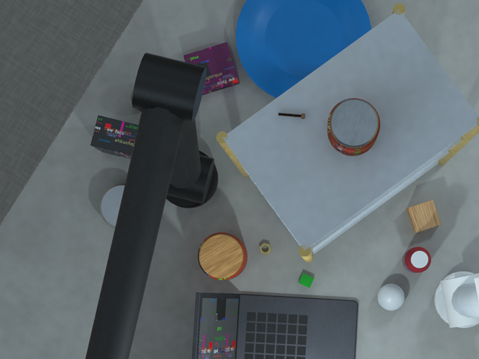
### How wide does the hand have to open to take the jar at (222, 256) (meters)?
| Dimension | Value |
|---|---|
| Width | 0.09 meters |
0.09 meters

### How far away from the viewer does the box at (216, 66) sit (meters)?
2.87 meters

